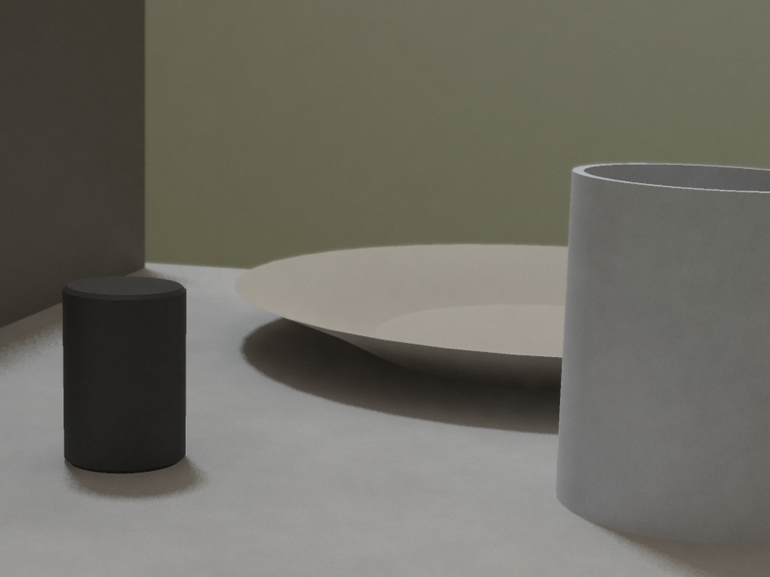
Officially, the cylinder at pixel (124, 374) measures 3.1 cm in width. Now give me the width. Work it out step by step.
Actual size ≈ 3.1 cm (given)
So the width is 3.1 cm.
